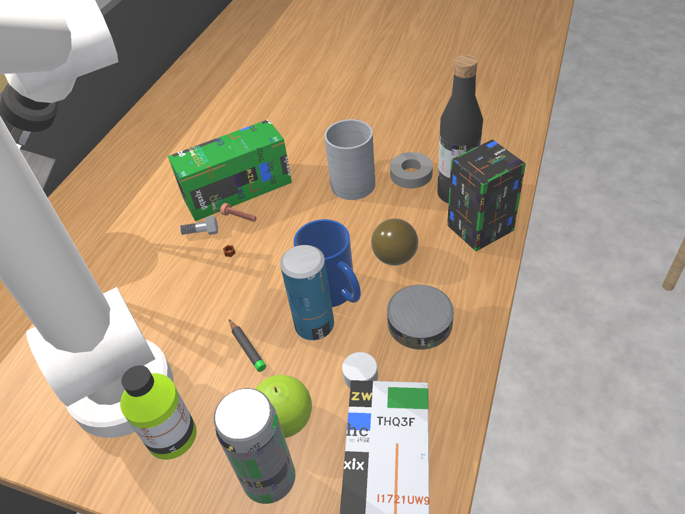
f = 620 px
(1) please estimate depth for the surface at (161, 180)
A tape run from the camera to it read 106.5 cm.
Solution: 106.5 cm
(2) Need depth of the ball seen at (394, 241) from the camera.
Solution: 84.4 cm
